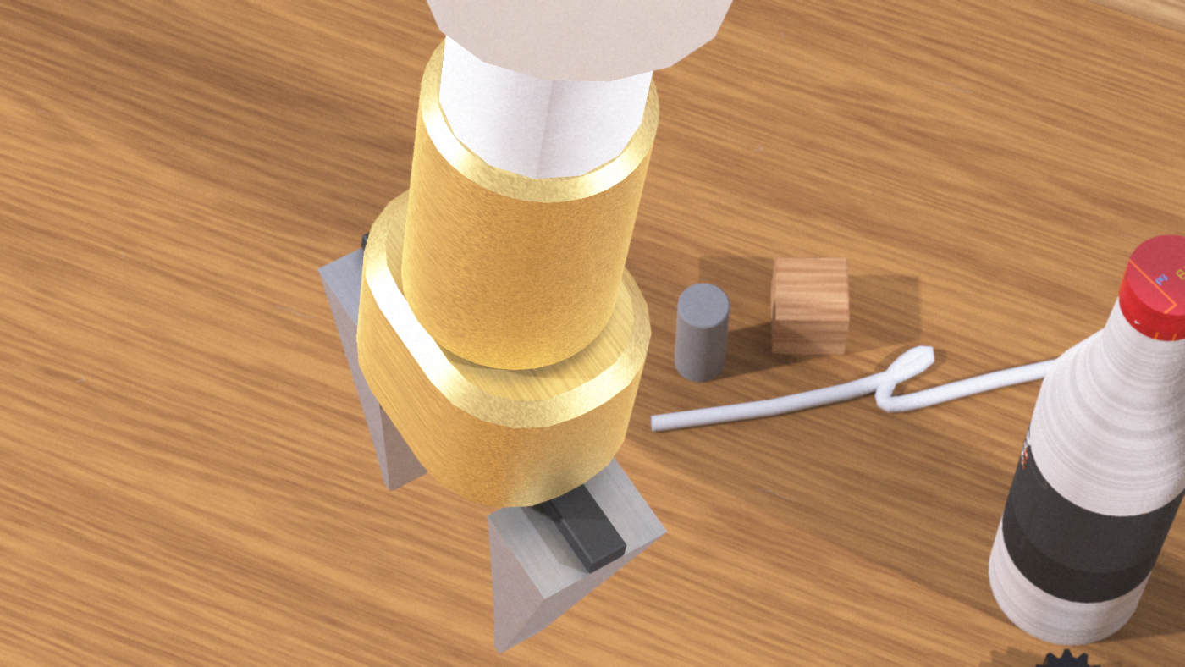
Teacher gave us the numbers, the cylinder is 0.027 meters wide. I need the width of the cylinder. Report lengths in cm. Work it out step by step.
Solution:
Actual size ~ 2.7 cm (from the question)
No estimate is needed, so the answer is 2.7 cm.
